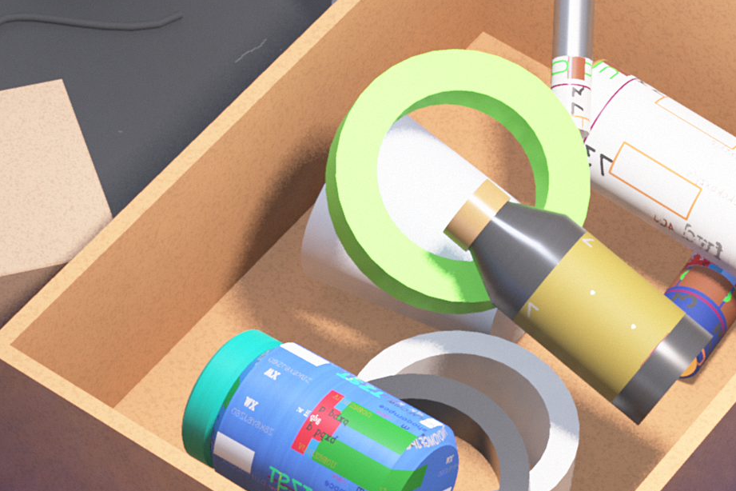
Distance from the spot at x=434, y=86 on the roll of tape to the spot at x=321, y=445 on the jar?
20 cm

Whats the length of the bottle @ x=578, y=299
12 cm

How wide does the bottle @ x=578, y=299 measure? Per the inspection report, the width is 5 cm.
5 cm

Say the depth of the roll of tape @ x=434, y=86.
182 cm

